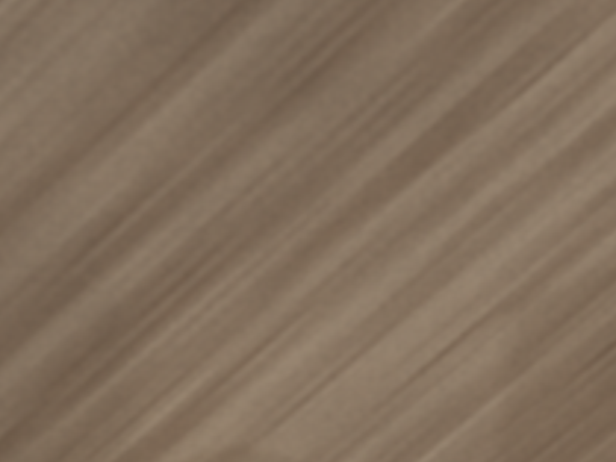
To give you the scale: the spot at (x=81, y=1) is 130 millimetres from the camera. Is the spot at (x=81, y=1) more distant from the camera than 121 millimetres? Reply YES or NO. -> YES
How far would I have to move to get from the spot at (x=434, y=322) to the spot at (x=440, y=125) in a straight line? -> Approximately 20 millimetres
